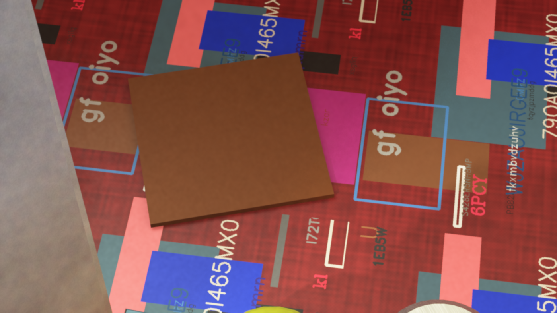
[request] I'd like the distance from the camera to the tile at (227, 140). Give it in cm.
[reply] 71.8 cm.
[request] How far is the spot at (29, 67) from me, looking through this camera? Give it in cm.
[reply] 46.5 cm.
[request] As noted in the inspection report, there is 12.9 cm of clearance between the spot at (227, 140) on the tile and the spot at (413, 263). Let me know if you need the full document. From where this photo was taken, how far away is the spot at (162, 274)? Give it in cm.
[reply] 67.4 cm.
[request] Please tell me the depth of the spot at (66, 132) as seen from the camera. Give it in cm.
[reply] 72.7 cm.
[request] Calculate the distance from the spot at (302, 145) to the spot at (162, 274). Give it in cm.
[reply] 11.1 cm.
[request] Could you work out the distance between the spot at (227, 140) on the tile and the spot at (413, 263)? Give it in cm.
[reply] 12.9 cm.
